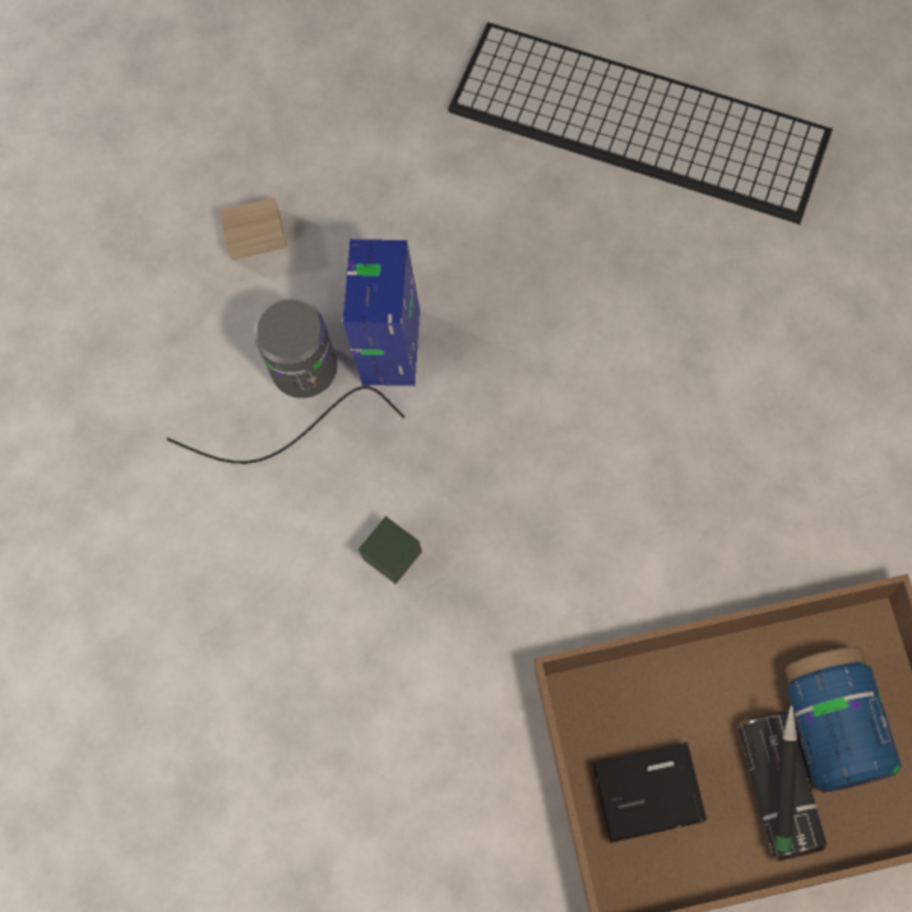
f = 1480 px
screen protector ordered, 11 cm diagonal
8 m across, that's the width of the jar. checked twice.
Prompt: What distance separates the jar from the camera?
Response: 141 cm

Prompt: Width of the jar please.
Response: About 8 cm, going by the photo. Is 8 m a typo?

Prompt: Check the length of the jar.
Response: 13 cm

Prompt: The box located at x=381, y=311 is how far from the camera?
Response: 148 cm

